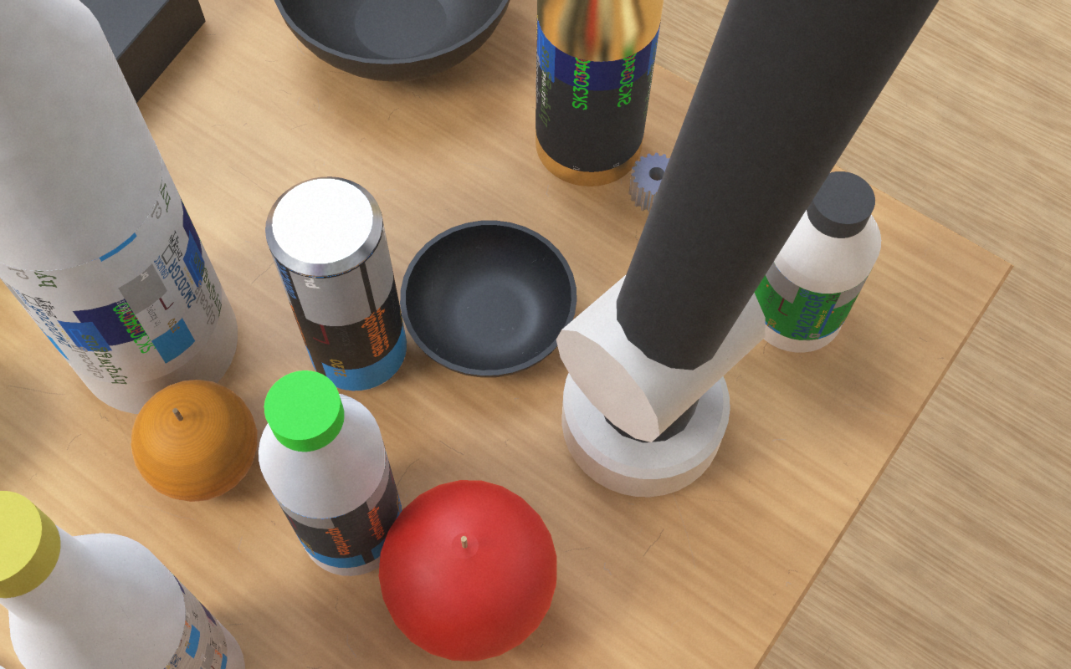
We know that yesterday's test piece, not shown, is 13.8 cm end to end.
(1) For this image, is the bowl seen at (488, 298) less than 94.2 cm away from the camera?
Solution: yep
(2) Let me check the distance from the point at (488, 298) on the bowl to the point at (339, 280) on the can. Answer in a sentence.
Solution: That's roughly 14.6 cm.
